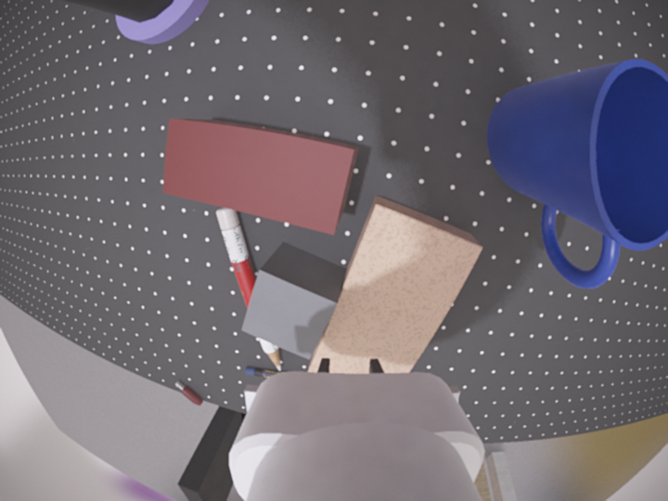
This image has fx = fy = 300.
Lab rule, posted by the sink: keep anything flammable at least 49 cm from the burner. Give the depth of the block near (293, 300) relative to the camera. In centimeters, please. approximately 18 cm
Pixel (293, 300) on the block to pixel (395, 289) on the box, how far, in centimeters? approximately 6 cm
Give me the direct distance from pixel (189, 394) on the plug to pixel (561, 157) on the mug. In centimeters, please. approximately 38 cm
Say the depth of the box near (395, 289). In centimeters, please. approximately 19 cm
